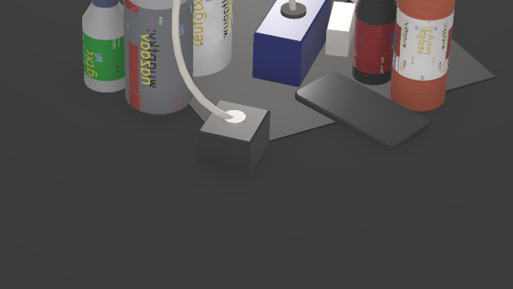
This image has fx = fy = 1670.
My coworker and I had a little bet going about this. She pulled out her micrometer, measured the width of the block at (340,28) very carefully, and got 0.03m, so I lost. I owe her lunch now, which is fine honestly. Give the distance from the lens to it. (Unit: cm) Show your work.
Real size ≈ 3.0 cm (from the question)
Edge pixels: (327, 27), (353, 30)
Size in pixels = √((353 − 327)² + (30 − 27)²) = 26 px
Depth = focal length × real size / size in pixels = 1670 × 3.0 / 26 = 192.7 cm
